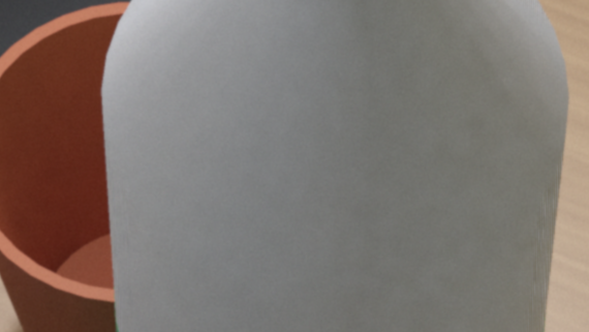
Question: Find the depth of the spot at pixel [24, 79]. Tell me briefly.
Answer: It's roughly 103.1 cm from the lens.

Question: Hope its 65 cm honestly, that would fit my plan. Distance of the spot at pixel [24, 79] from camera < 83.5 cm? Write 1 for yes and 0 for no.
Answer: 0

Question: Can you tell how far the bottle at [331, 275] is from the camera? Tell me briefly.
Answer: The depth is 82 cm.

